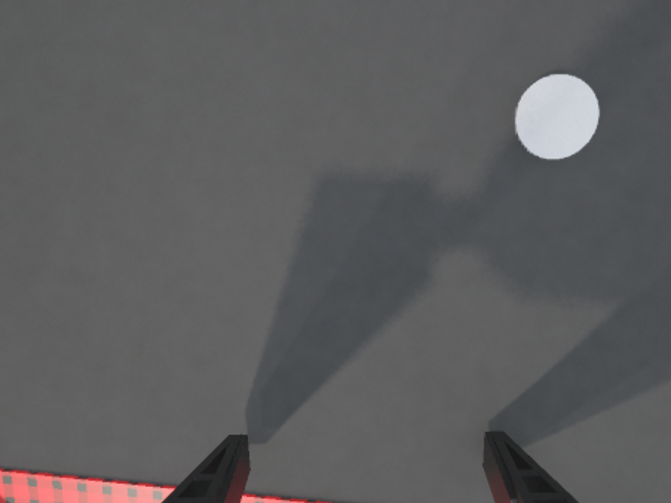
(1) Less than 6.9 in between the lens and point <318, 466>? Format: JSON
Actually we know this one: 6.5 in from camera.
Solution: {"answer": true}
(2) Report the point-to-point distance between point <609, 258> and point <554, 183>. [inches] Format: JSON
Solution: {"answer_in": 1}
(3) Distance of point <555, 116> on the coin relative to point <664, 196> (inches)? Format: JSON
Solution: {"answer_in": 1.4}
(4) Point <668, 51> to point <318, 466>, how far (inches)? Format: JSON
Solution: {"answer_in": 5.6}
